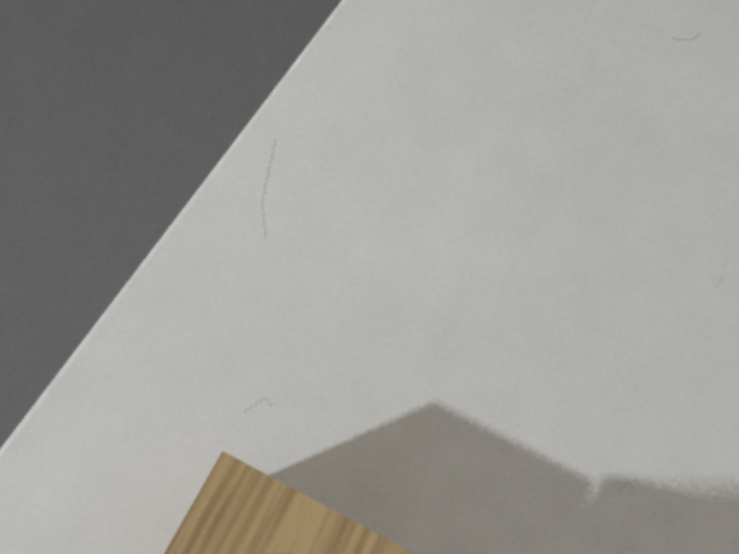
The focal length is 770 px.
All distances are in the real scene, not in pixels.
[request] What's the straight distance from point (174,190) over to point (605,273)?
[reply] About 925 millimetres, straight-line.
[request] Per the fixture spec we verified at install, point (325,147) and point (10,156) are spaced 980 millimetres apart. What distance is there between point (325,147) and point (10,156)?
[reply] The answer is 980 millimetres.
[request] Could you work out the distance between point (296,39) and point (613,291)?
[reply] Straight line: 1090 millimetres.
